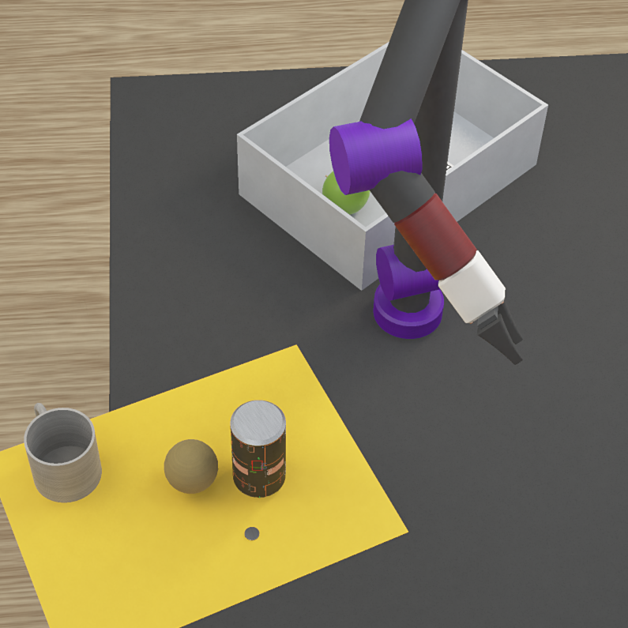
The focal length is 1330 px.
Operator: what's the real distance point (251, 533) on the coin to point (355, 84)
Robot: ~0.76 m
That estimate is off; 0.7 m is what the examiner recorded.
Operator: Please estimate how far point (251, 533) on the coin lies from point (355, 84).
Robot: 0.7 m
